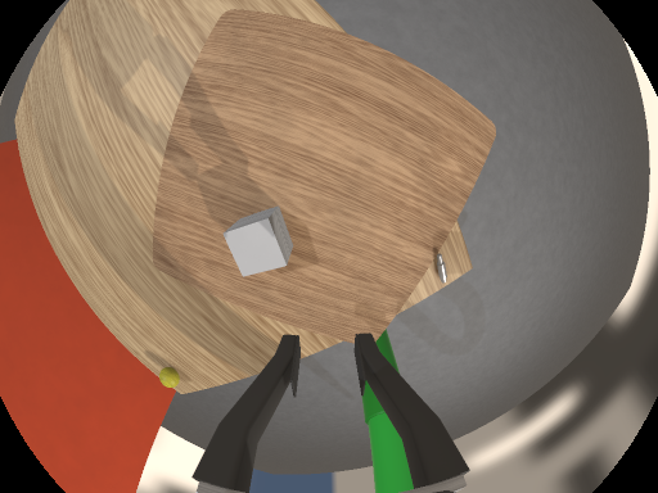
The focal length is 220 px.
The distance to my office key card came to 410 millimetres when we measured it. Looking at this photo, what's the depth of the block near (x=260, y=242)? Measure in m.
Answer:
0.162 meters.
